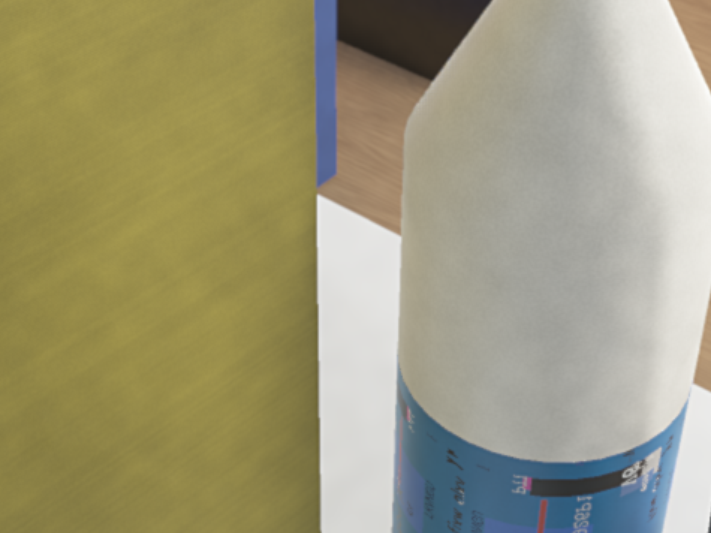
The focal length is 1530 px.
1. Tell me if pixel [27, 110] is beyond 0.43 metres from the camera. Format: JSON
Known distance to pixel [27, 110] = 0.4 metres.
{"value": false}
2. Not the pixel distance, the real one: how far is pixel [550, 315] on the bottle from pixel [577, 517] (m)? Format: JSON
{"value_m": 0.11}
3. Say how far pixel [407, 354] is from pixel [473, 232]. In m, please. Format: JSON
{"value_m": 0.09}
